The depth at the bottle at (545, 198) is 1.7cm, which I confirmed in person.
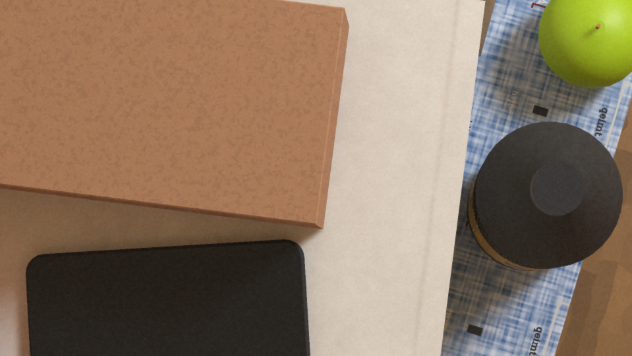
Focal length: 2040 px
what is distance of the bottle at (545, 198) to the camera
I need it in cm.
1.7cm can't be right. It looks like about 114.1cm.
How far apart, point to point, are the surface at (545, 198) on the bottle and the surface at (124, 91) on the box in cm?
about 24.4cm
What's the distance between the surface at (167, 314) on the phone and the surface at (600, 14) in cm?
about 41.3cm
